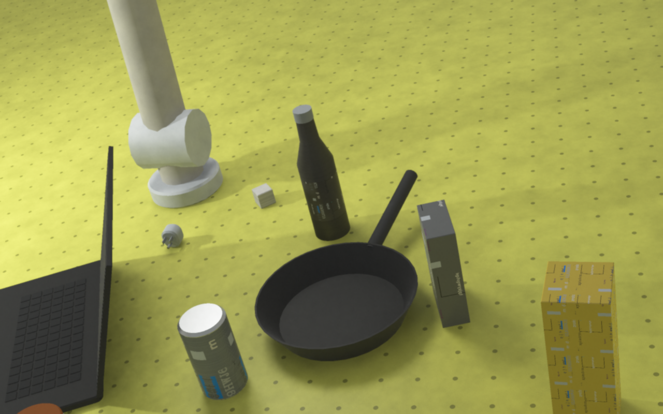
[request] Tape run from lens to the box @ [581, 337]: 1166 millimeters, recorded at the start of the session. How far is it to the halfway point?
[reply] 583 millimeters.
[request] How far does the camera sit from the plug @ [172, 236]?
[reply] 1903 millimeters.
